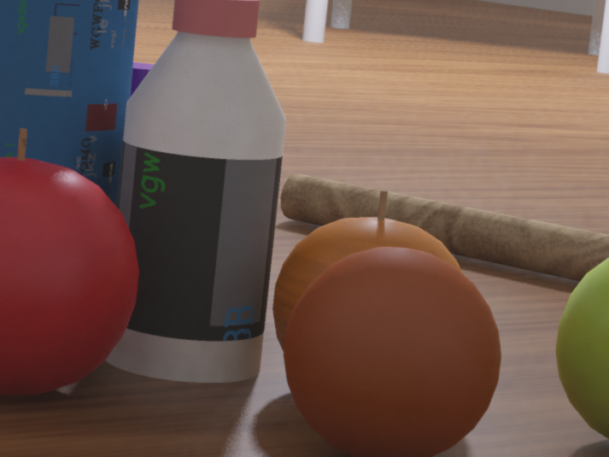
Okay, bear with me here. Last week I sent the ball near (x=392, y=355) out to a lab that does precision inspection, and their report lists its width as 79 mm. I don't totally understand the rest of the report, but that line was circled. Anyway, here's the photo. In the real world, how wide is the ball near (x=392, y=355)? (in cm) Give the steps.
Actual size = 7.9 cm (your figure)
Answer: 7.9 cm
